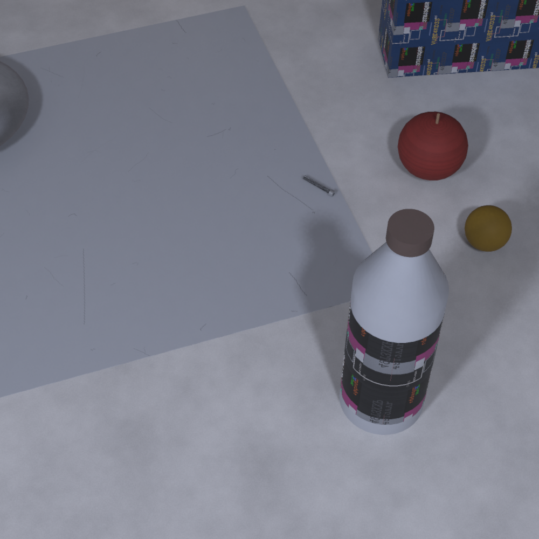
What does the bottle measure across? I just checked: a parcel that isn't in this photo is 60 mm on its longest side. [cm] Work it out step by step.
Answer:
Depth ≈ 79.7 cm
Edges: (349, 315), (441, 328)
Apparent span = √((441 − 349)² + (328 − 315)²) = 93 px
Focal length ≈ 1150 px
Physical span = depth × apparent span ÷ focal length = 79.7 × 93 ÷ 1150 = 6.4 cm
